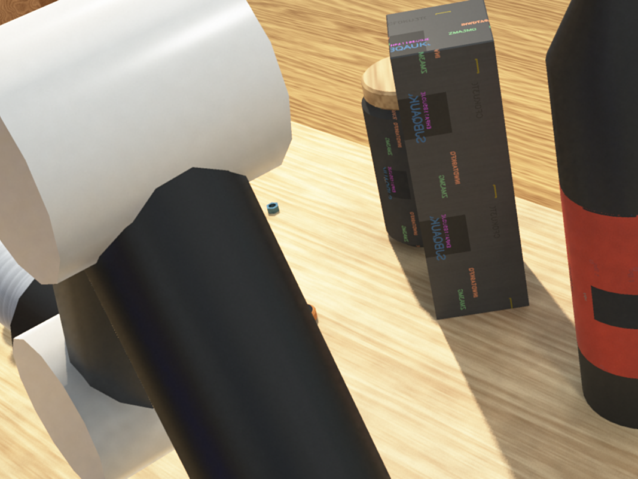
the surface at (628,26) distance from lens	70.3 cm
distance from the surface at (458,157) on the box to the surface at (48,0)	284.7 cm
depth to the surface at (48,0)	356.8 cm
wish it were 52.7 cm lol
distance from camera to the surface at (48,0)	356.8 cm
